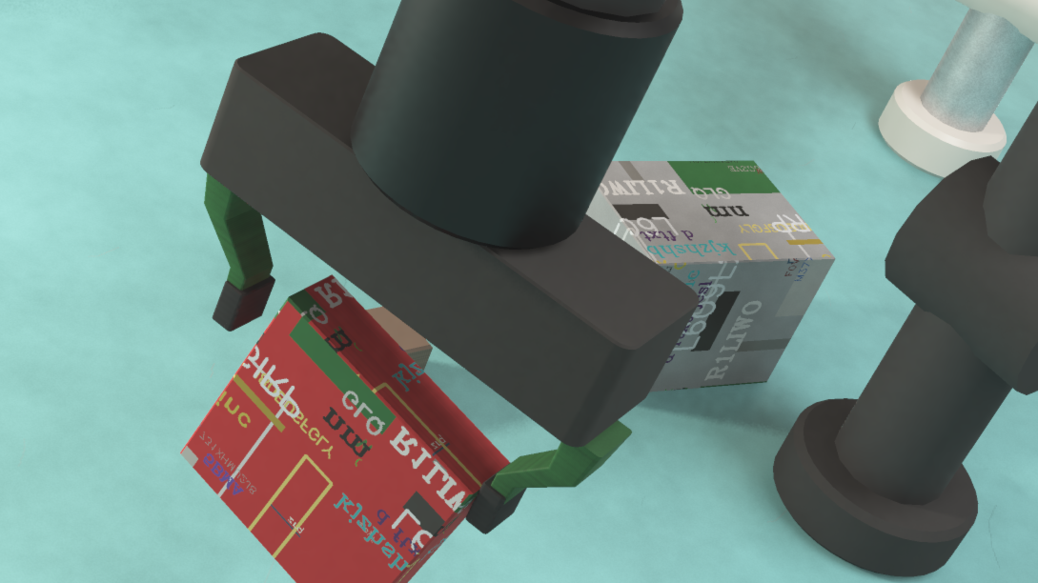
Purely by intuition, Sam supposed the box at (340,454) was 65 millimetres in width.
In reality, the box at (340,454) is 89 millimetres wide.
